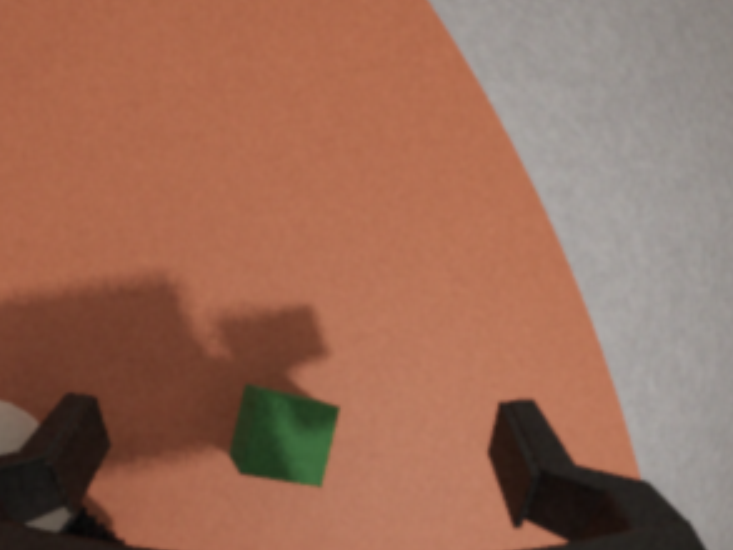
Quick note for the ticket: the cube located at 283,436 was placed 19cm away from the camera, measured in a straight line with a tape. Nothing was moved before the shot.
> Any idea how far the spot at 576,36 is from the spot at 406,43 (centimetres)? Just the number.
233.6
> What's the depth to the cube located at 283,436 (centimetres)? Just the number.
19
